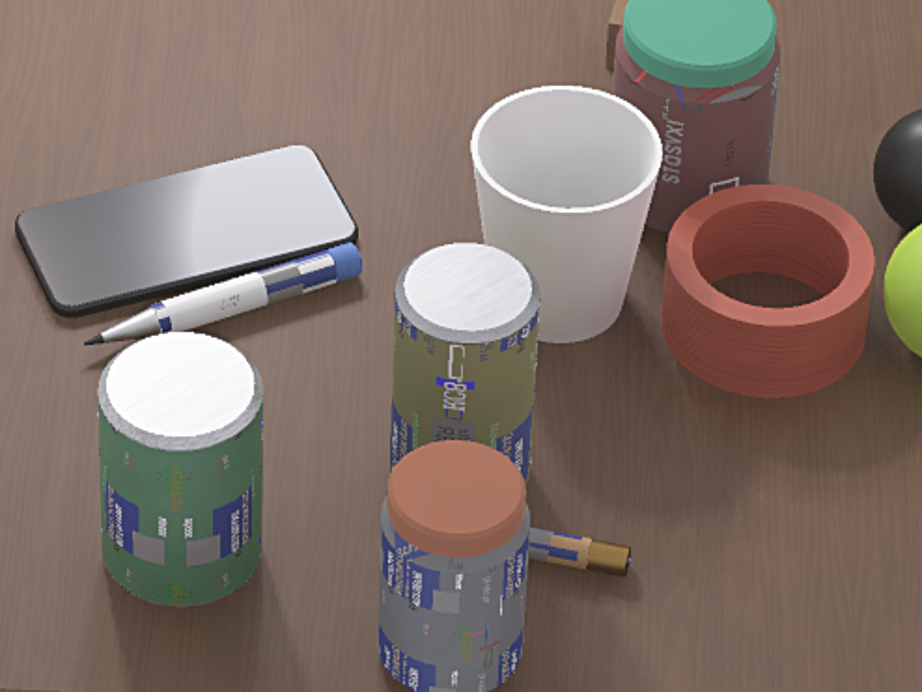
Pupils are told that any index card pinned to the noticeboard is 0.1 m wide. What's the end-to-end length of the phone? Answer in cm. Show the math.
Depth: about 231.9 cm
Edges: (32, 268), (338, 192)
Span in the image = sqrt((338 - 32)^2 + (268 - 192)^2) = 315 px
Focal length: about 4670 px
Real span = depth * span in the image / focal length = 231.9 * 315 / 4670 = 15.6 cm
